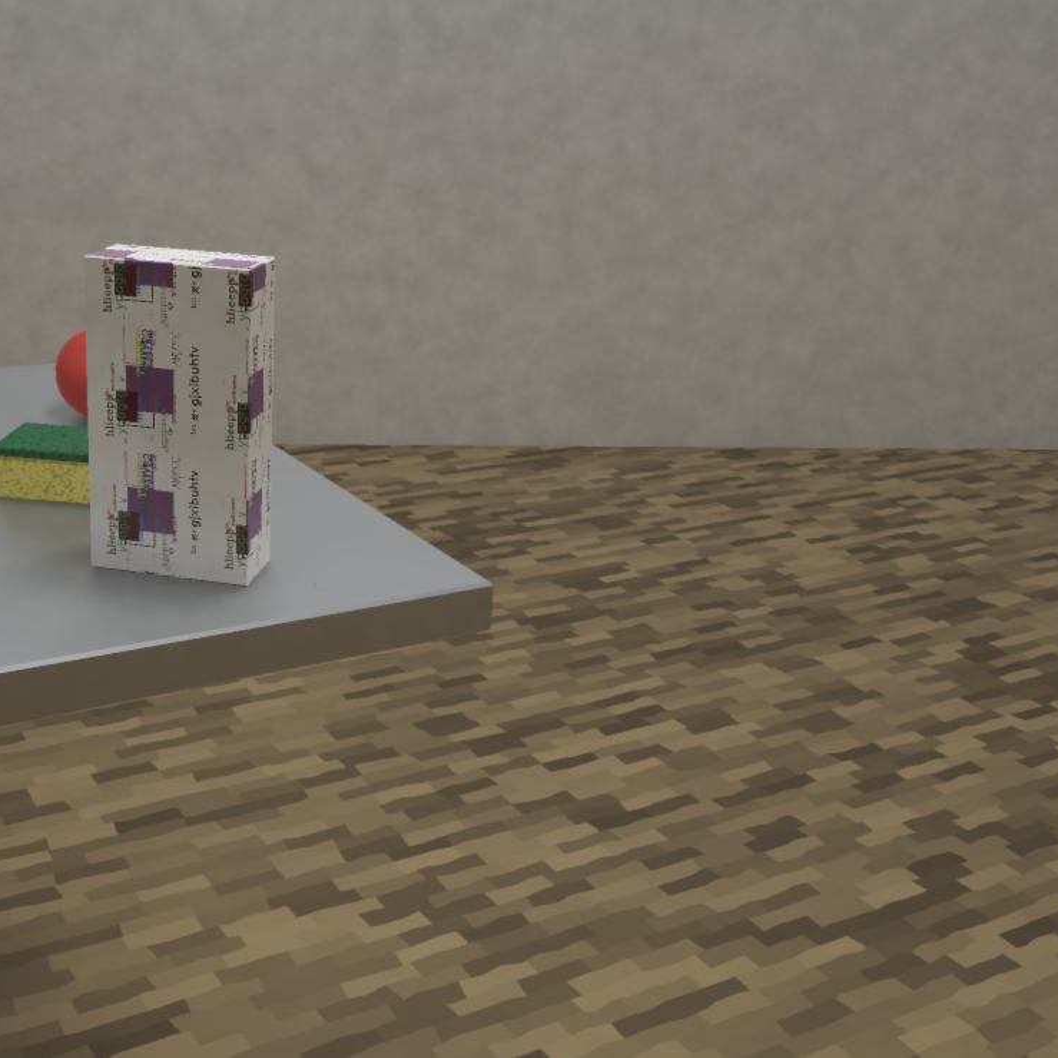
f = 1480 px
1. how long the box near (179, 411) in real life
17.5 cm
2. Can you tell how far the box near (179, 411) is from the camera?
76.9 cm
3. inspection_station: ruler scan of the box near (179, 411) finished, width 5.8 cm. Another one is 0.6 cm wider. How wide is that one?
6.4 cm
